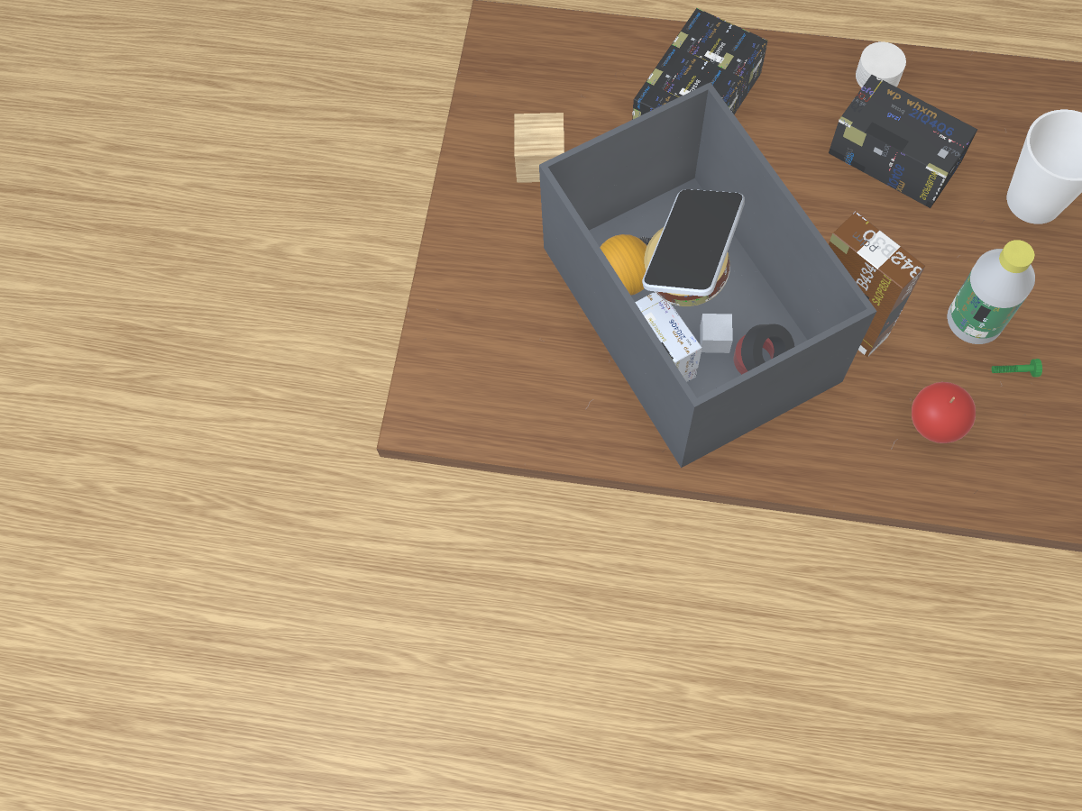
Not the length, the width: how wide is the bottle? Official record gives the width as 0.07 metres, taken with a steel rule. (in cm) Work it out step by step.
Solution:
Actual size ≈ 7.0 cm, as given
So the width is 7.0 cm.
